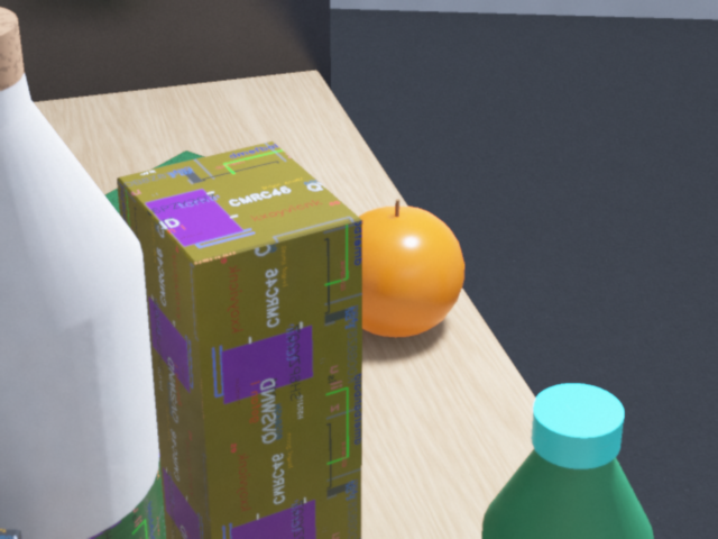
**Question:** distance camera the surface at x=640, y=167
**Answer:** 122.5 inches

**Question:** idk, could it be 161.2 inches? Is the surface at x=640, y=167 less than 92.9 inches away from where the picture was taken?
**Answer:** No

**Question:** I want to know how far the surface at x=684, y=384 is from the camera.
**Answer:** 96.3 inches

